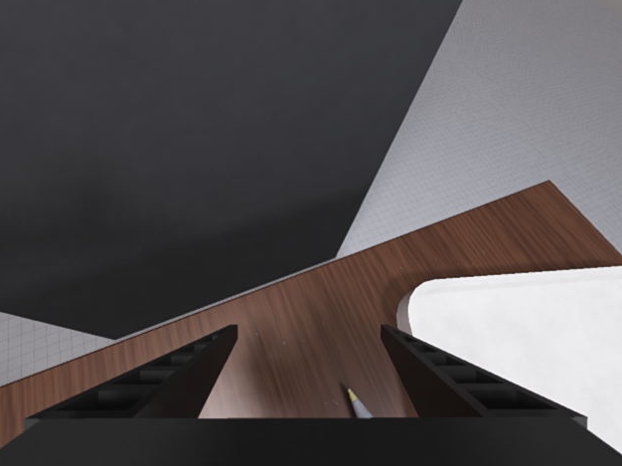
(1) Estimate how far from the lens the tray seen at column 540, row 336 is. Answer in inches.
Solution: 10.6 inches
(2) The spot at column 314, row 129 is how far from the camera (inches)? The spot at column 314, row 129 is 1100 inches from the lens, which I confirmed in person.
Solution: That 1100 inches doesn't fit this picture. I'd estimate 21 inches.
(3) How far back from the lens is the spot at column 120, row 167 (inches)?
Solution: 17 inches
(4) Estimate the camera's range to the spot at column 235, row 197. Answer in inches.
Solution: 24.1 inches
